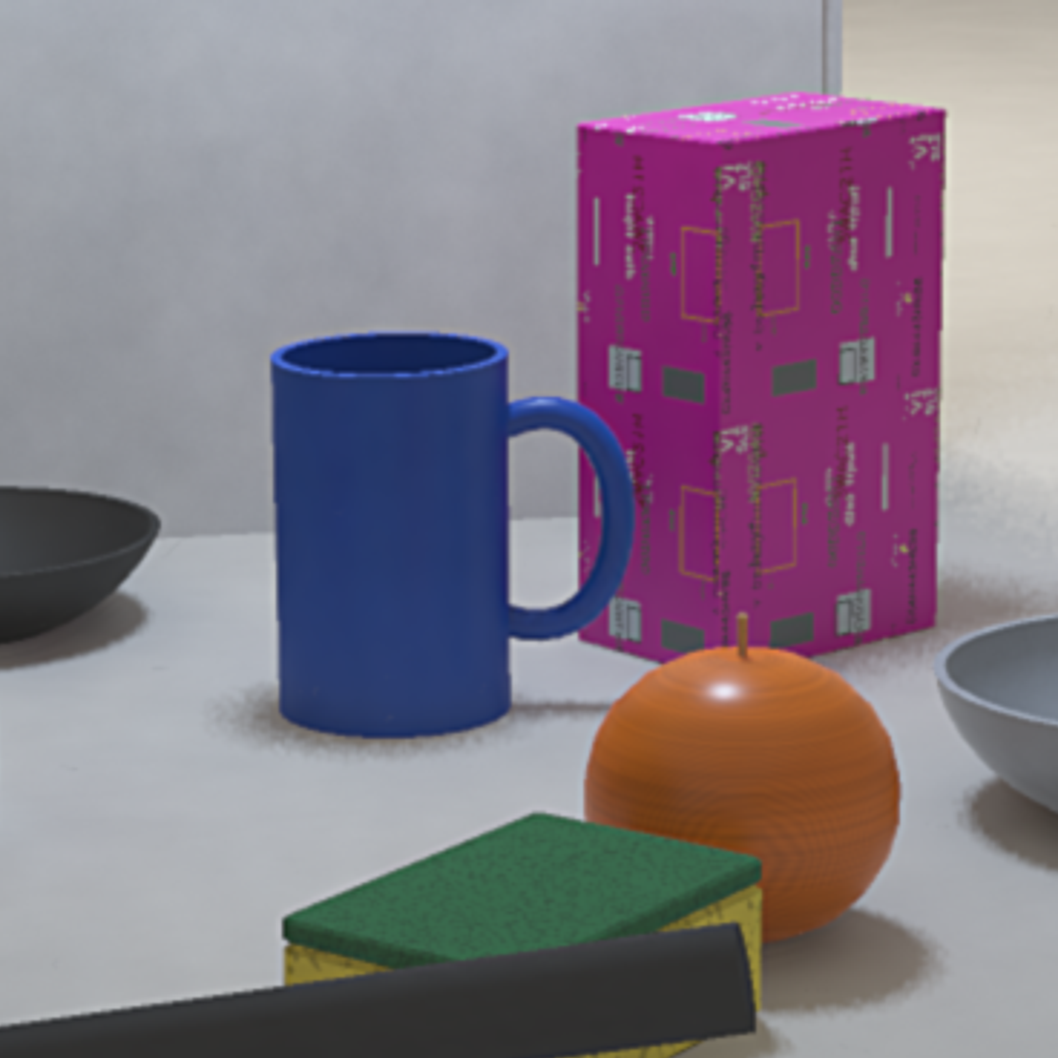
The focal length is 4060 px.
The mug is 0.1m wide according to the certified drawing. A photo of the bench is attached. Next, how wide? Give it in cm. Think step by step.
True size = 10.0 cm (your figure)
No estimate is needed, so the answer is 10.0 cm.
